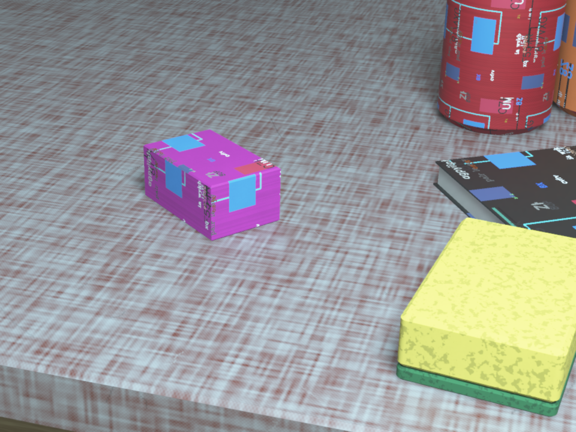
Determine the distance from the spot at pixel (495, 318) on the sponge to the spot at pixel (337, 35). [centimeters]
48.4 cm.
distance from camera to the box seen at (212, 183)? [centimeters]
51.8 cm.
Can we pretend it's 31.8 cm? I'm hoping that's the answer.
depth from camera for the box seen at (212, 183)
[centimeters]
51.8 cm.
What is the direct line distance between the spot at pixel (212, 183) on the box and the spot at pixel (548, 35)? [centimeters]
24.8 cm.
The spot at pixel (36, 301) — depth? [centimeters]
47.2 cm.
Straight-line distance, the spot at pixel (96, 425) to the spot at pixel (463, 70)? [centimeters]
33.9 cm.
